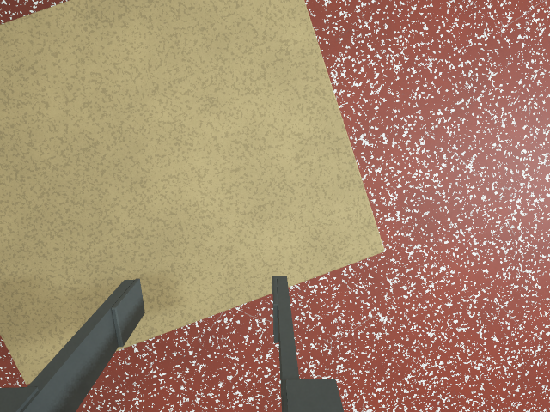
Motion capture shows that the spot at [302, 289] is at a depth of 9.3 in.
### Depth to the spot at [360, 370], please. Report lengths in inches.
The depth is 9.7 in.

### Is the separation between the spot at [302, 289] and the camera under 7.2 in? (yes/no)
No.

